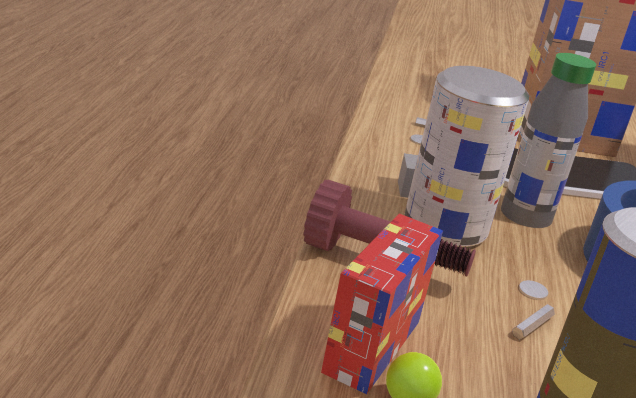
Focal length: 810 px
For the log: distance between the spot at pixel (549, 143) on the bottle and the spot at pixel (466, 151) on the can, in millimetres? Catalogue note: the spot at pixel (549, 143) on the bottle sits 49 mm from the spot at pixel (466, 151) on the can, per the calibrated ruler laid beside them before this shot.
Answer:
Straight line: 49 mm.
